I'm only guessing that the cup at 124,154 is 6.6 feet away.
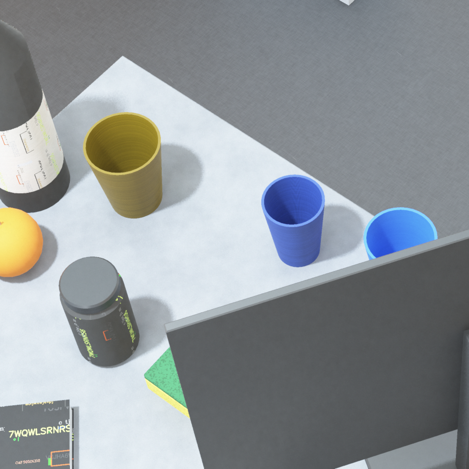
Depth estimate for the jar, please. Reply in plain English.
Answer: Relative to the camera, the jar sits at a depth of 4.8 feet.
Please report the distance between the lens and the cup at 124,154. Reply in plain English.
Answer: The cup at 124,154 sits 5.5 feet from the camera.
